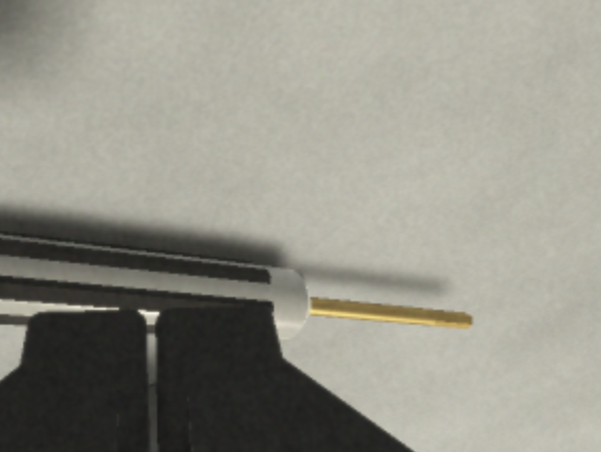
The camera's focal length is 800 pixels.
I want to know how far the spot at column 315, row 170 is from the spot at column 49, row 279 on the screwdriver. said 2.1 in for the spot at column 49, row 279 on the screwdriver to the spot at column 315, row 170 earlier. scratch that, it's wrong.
1.7 in
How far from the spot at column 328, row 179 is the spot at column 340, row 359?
2.4 in
